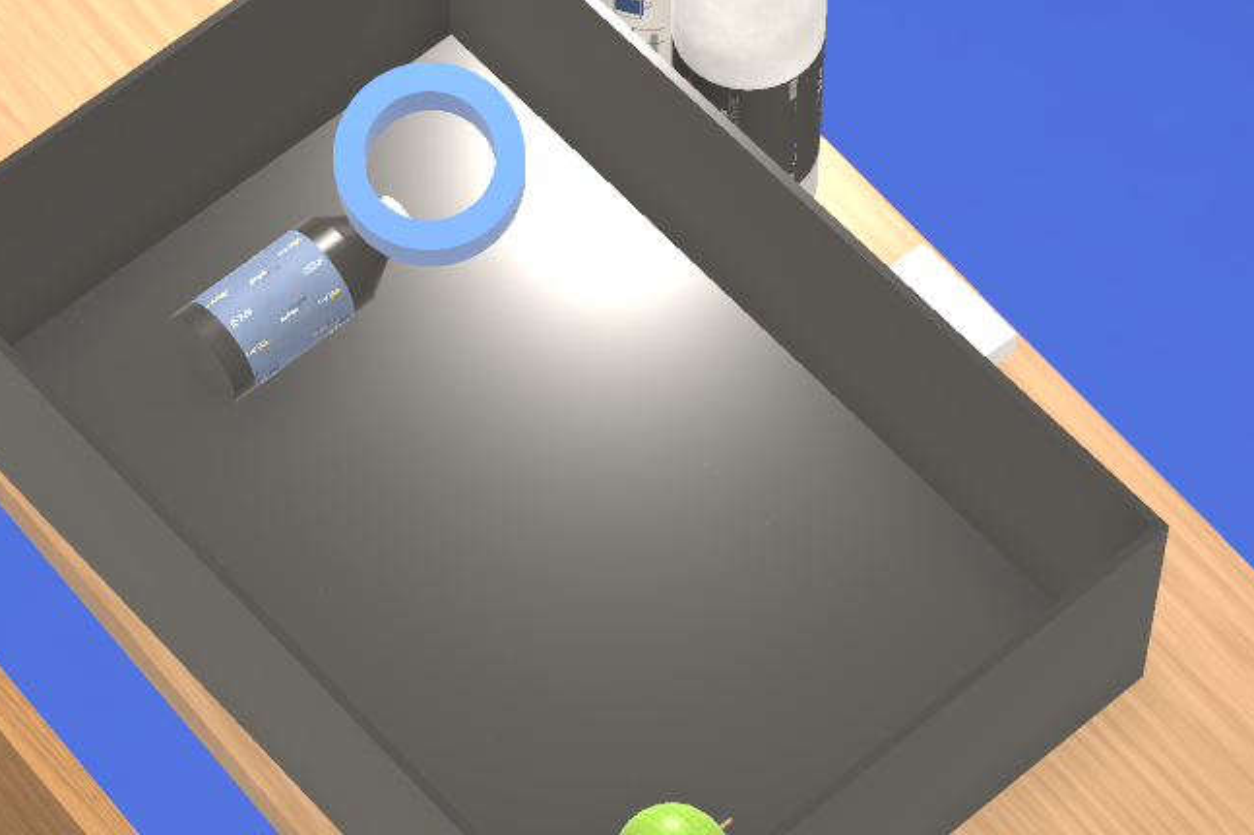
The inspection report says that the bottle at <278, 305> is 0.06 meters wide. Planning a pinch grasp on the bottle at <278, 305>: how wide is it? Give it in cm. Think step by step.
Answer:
Real size ≈ 6.0 cm (given)
There's nothing to calculate: the width is 6.0 cm.
